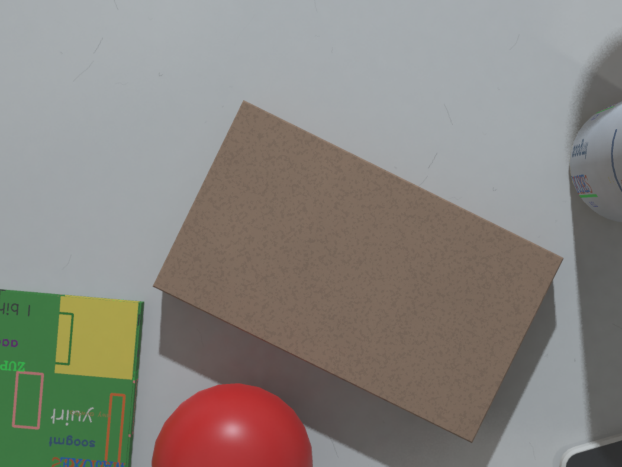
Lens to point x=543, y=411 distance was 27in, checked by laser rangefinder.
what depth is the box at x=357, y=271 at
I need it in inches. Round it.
Depth: 26in.
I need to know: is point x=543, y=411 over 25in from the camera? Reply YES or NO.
YES
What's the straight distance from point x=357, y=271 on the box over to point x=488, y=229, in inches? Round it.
It comes to 3in.
